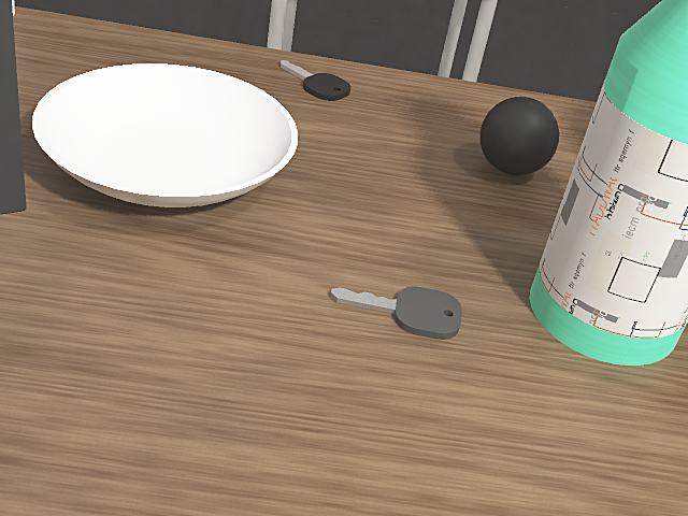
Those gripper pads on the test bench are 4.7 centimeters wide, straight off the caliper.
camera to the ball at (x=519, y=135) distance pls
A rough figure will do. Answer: 45 centimeters.
